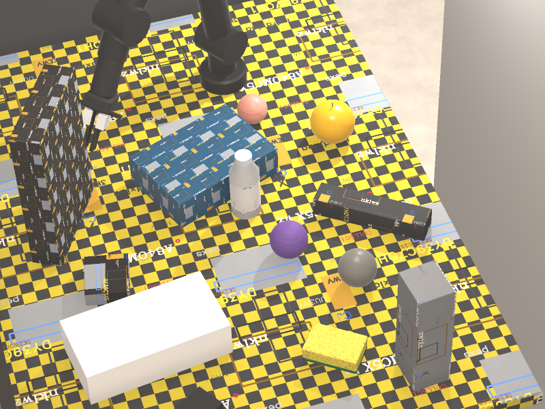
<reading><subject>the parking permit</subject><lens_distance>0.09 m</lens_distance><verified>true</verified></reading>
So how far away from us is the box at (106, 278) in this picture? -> 2.87 m.
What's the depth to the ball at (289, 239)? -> The ball at (289, 239) sits about 2.88 m away.
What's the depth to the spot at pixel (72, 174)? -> Roughly 2.91 m from the viewpoint.
